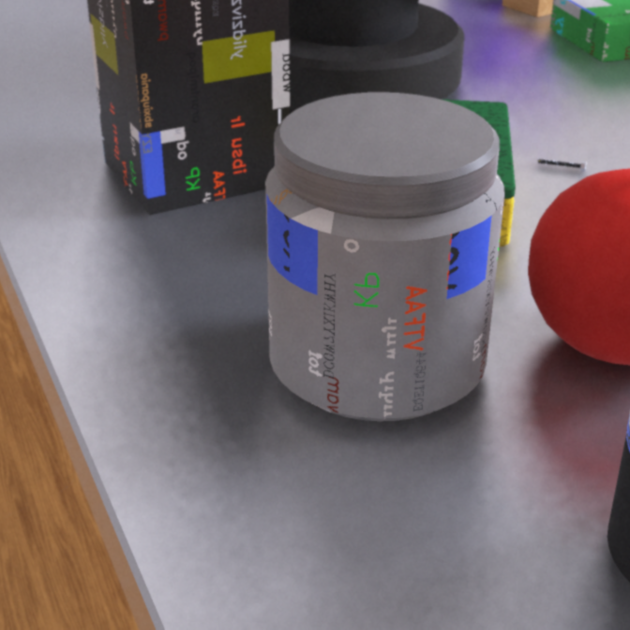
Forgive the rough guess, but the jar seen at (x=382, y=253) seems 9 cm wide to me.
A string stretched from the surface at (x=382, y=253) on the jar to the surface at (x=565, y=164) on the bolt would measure 26 cm.
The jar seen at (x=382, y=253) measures 8 cm across.
